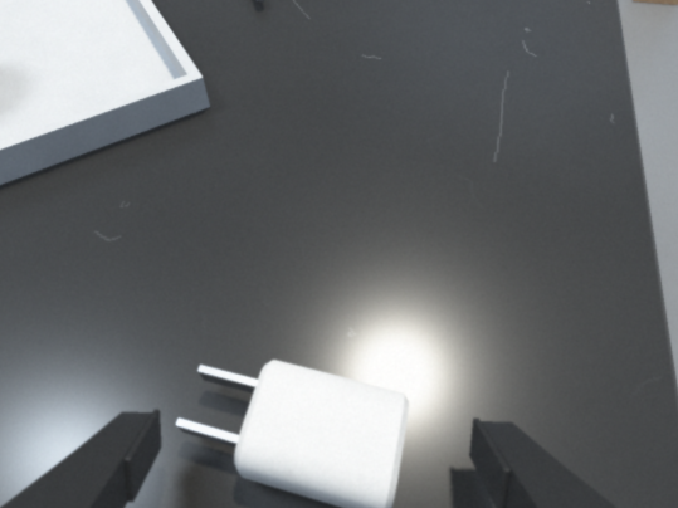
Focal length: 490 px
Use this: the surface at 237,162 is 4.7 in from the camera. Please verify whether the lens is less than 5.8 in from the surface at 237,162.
Yep
